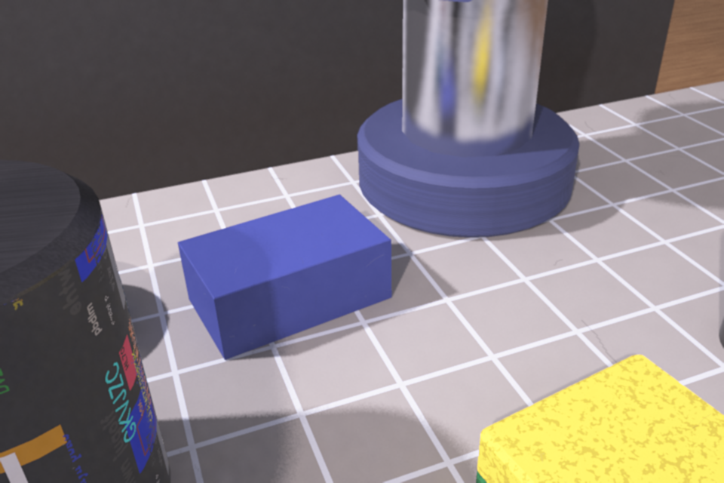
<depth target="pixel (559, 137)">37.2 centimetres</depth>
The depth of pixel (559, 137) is 37.2 centimetres.
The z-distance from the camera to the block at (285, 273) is 27.9 centimetres.
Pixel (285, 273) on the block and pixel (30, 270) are 13.4 centimetres apart.
